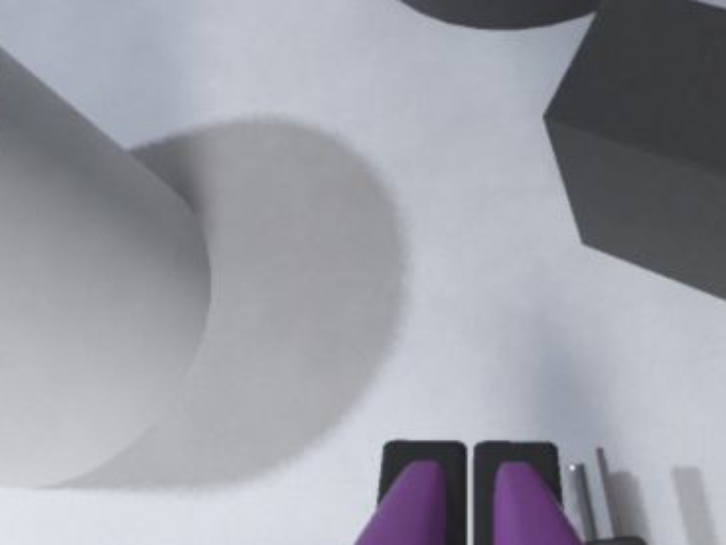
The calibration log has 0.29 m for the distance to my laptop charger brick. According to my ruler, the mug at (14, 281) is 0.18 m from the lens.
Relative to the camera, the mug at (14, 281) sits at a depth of 0.18 m.
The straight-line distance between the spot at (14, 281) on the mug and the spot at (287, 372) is 0.071 m.
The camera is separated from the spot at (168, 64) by 0.276 m.
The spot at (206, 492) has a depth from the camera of 0.227 m.
